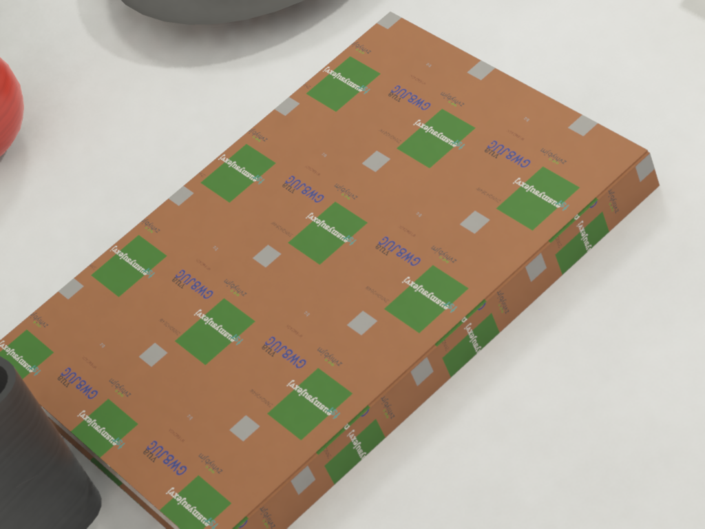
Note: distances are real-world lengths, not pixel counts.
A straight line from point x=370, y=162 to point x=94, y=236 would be 136mm long.
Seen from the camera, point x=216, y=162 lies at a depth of 901mm.
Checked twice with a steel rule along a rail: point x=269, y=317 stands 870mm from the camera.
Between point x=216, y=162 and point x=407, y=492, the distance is 204mm.
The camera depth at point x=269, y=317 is 870mm.
